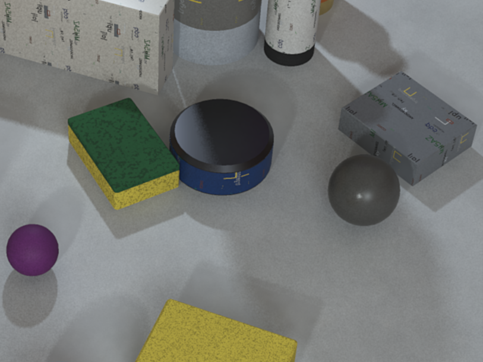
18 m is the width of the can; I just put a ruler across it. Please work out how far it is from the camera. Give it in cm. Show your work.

18 m can't be right, so I'll go by the picture.
True span ≈ 8.3 cm
Edge pixels: (169, 147), (272, 147)
Apparent span = 272 − 169 = 103 px
Focal length ≈ 1310 px
Depth = focal length × true span ÷ apparent span = 1310 × 8.3 ÷ 103 = 105.6 cm
